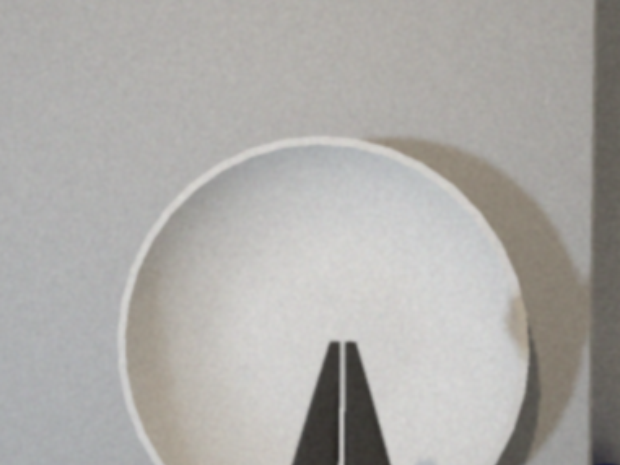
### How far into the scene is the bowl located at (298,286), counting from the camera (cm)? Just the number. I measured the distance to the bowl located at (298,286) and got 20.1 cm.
20.1

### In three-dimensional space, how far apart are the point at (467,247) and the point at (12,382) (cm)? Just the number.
19.7

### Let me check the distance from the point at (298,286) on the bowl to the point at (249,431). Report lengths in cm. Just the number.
5.8

